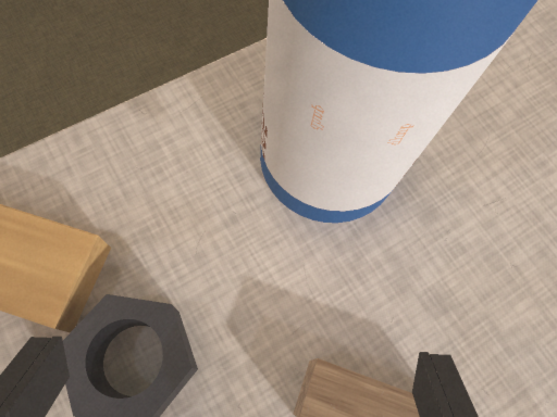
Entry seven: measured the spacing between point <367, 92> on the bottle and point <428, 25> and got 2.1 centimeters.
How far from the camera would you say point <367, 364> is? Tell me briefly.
15.5 centimeters.
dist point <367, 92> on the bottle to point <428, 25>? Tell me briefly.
According to the information above, 2.1 centimeters.
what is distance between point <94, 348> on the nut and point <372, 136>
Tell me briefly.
Straight line: 10.1 centimeters.
